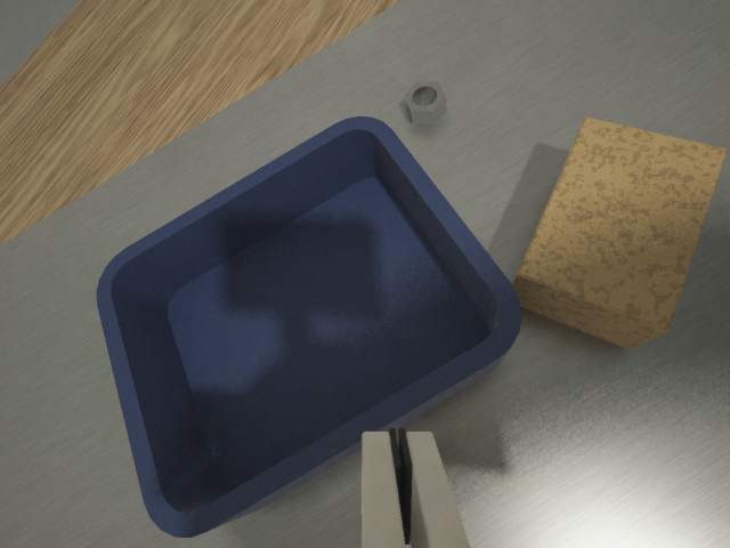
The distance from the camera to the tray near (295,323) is 18.3 cm.
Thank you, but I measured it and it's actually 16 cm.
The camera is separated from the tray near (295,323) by 16 cm.
